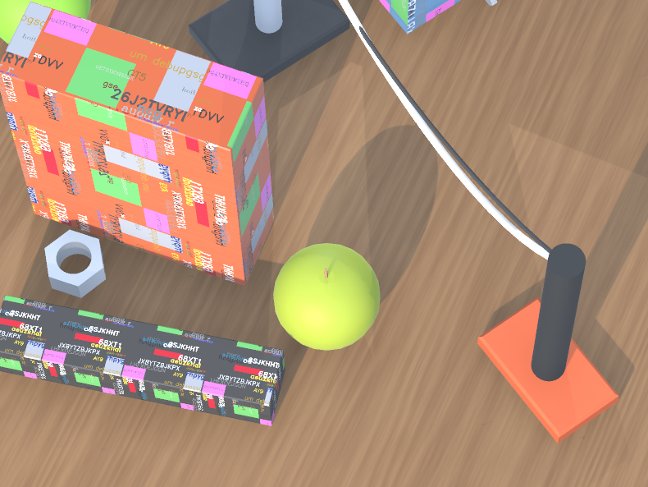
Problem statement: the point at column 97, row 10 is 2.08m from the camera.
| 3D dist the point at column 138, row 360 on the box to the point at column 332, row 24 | 0.34m |
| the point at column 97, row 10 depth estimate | 2.08m |
